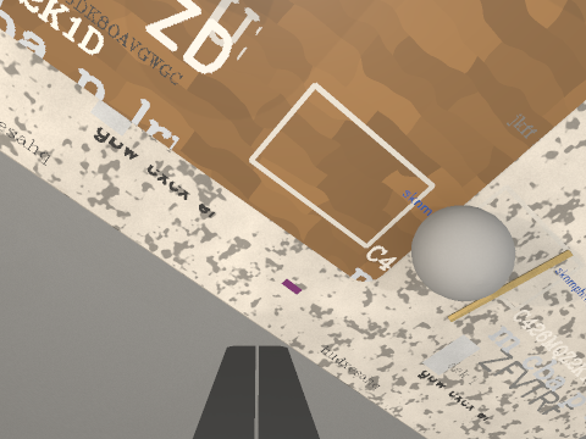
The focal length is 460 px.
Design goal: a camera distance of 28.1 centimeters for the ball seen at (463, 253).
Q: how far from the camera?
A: around 19 centimeters
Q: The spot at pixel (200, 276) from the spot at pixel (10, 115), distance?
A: around 11.6 centimeters
